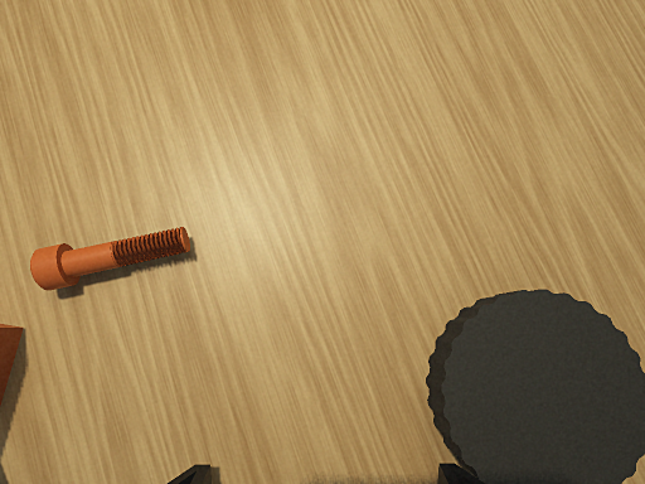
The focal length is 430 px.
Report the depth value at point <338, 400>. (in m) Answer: 0.124 m
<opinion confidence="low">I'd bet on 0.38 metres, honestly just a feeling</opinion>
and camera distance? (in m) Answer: 0.124 m
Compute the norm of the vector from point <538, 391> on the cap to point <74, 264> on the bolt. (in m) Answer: 0.13 m
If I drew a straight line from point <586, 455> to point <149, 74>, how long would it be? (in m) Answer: 0.17 m
